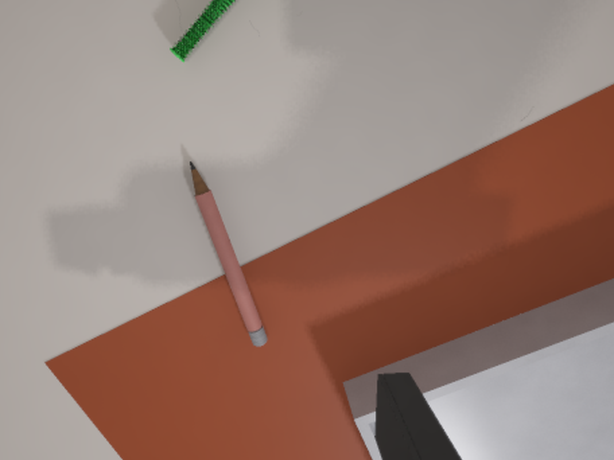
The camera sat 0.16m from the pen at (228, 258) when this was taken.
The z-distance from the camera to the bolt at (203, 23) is 0.135m.
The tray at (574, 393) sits 0.202m from the camera.
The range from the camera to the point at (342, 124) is 0.157m.
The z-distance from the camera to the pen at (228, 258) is 0.16m.
